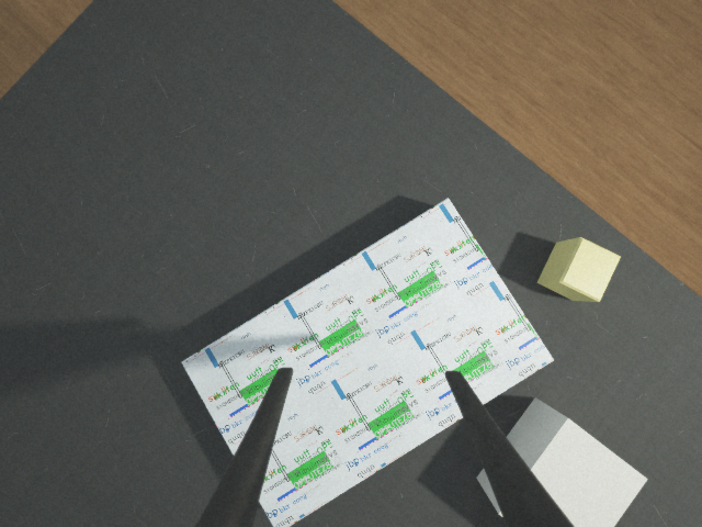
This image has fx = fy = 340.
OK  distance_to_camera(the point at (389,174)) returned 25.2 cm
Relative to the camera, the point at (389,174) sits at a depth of 25.2 cm.
